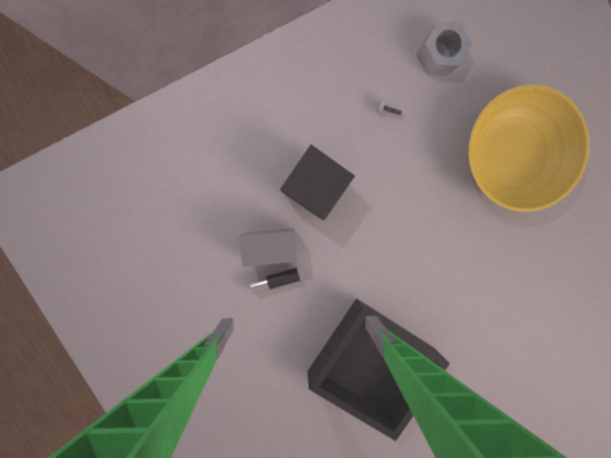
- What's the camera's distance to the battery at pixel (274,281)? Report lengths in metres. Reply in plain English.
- Its depth is about 0.279m.
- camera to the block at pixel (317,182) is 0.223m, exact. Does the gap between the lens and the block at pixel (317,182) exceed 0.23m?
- no
